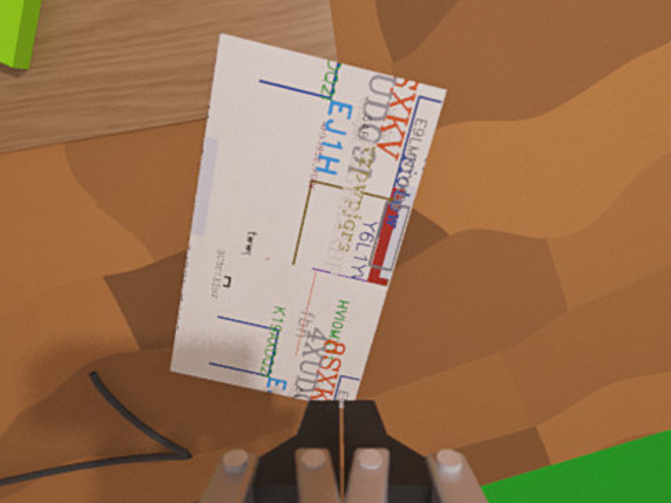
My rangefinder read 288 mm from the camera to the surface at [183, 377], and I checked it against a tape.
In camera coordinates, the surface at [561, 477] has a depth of 1319 mm.
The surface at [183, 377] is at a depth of 288 mm.
